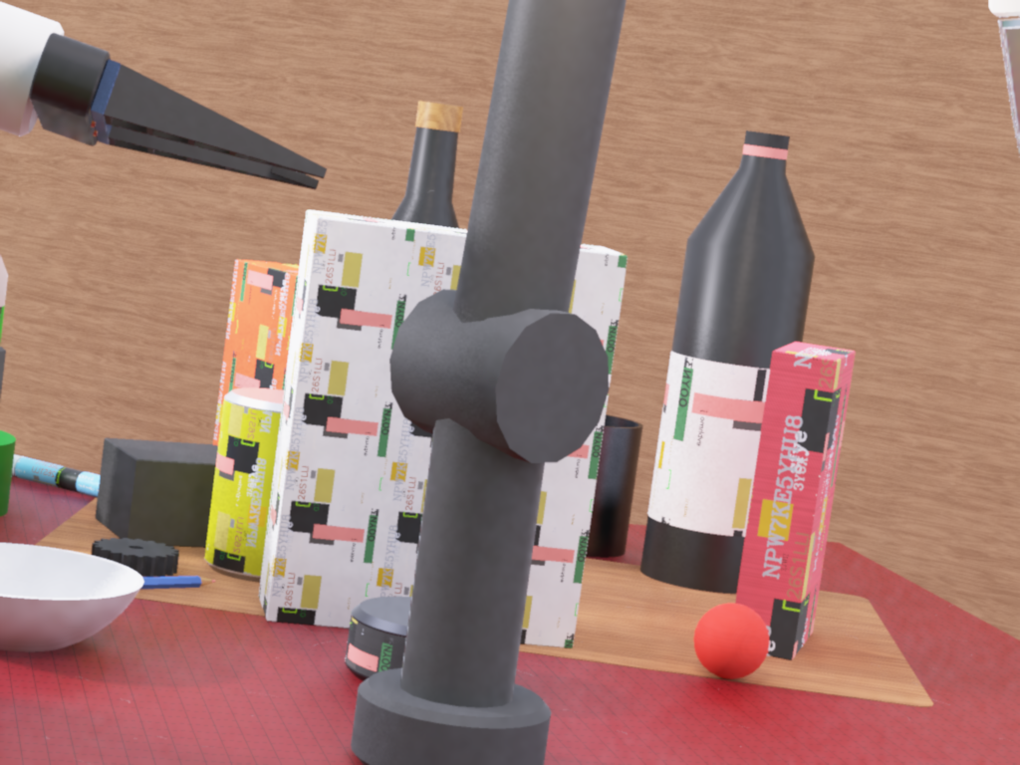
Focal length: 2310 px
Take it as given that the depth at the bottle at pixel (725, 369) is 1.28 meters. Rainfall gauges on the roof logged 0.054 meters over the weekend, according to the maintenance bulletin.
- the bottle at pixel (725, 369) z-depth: 1.28 meters
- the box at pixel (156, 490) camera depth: 1.21 meters
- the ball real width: 0.03 meters
